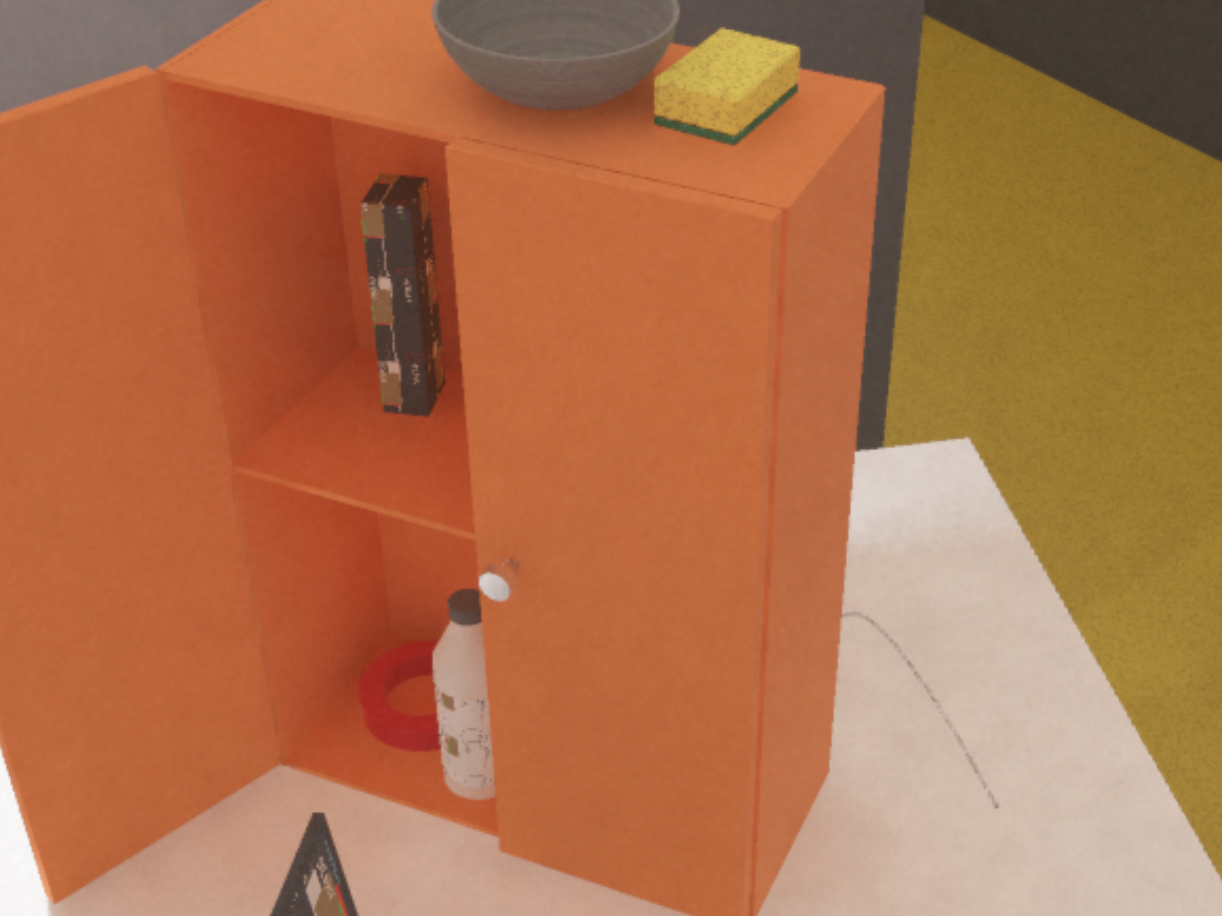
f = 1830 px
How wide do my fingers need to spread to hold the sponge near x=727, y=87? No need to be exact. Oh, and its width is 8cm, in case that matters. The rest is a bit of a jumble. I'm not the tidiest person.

8cm.

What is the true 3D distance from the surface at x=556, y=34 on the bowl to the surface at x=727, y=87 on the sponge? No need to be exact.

16cm.

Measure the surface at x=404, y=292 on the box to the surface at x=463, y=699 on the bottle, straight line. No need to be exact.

33cm.

